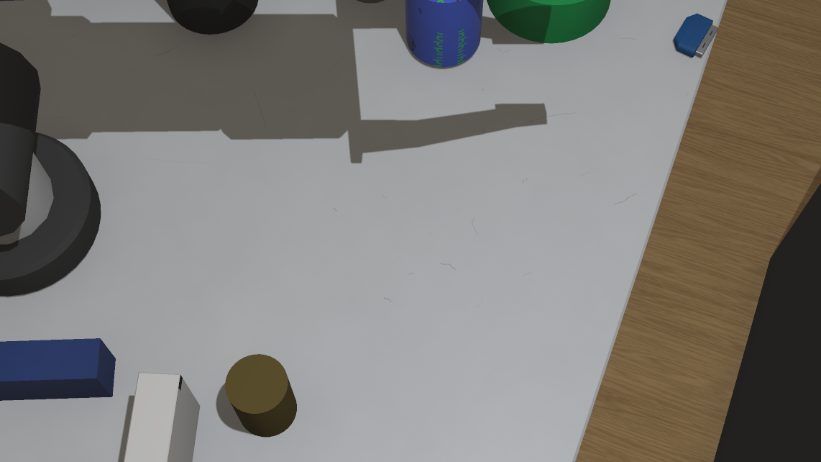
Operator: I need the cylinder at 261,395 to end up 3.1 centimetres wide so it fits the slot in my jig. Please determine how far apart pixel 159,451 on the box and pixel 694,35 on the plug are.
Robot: 52.8 centimetres
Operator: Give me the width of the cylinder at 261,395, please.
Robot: 3.9 centimetres
